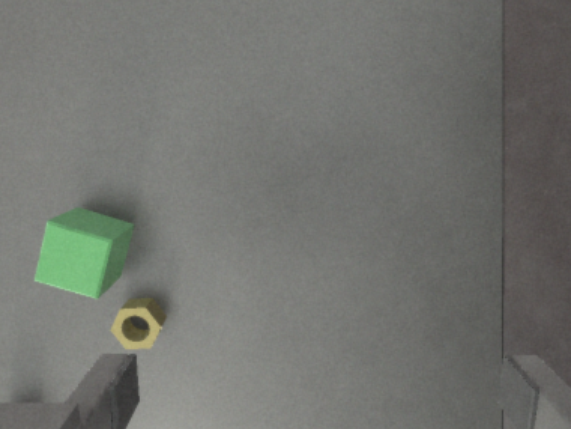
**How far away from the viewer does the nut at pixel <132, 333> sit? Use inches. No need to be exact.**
10 inches.

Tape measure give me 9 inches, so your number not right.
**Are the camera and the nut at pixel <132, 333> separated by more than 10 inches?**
No.

